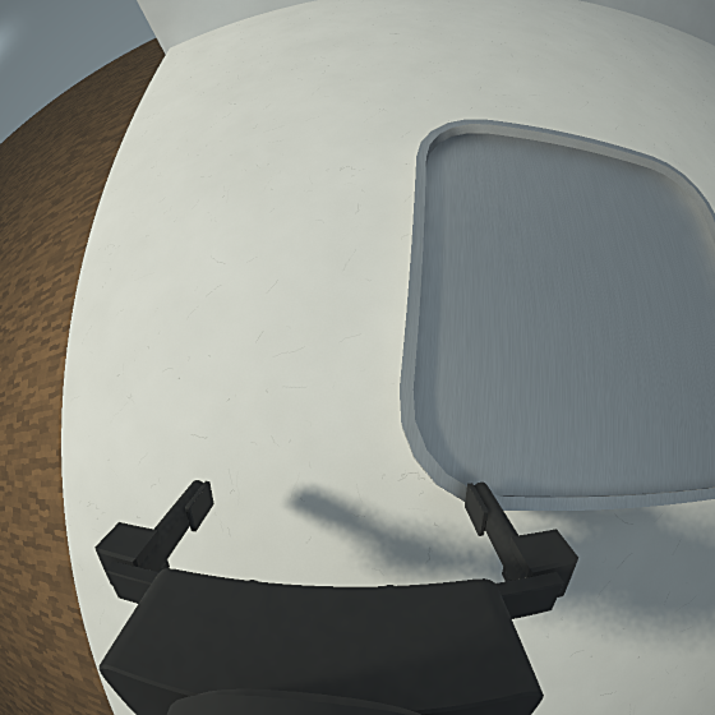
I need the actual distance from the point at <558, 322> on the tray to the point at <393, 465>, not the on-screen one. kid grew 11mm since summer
114mm
